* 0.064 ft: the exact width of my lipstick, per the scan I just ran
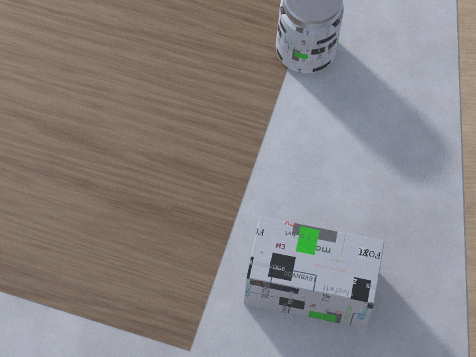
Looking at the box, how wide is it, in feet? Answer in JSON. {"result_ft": 0.4}
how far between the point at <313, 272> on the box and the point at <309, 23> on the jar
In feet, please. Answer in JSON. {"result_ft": 0.8}
